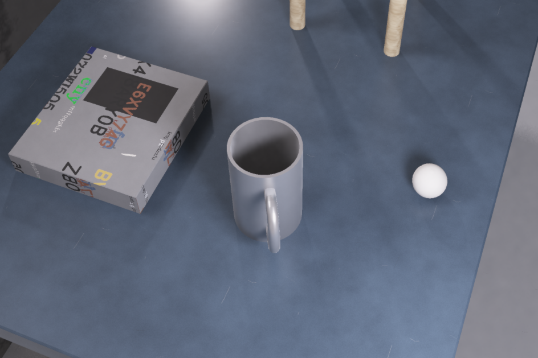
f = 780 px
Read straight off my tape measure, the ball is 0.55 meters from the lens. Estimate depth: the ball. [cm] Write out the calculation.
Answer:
Distance from the camera = 55.0 cm, as given
No estimate is needed, so the answer is 55.0 cm.
